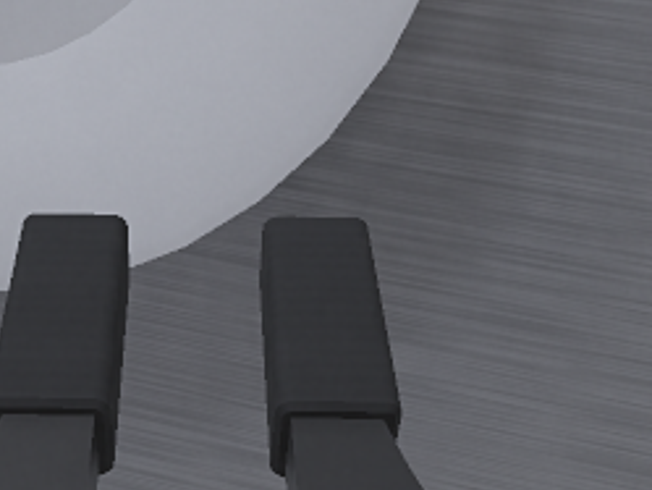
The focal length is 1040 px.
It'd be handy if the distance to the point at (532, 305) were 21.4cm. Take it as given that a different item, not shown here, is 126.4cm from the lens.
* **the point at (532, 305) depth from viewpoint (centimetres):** 17.7
